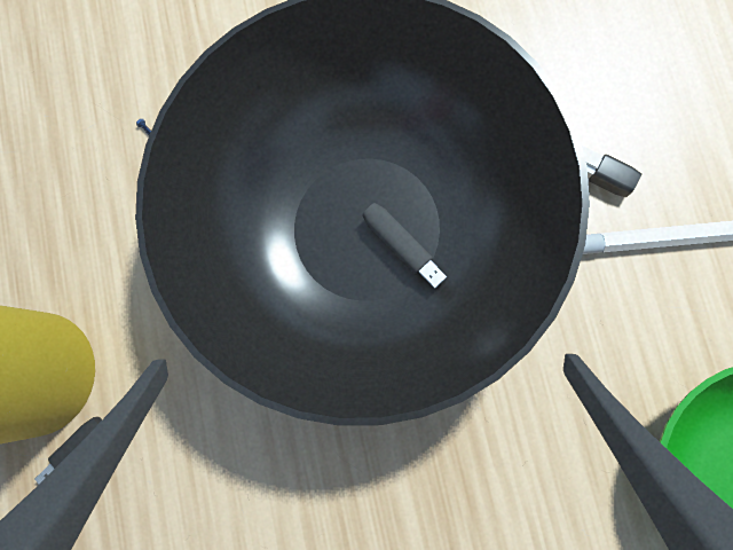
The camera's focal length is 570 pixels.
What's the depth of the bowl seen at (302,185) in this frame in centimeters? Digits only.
31.3
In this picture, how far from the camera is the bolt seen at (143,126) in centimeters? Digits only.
32.5
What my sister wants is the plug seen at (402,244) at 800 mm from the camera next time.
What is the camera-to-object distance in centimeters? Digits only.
29
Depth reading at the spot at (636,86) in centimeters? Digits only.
31.5
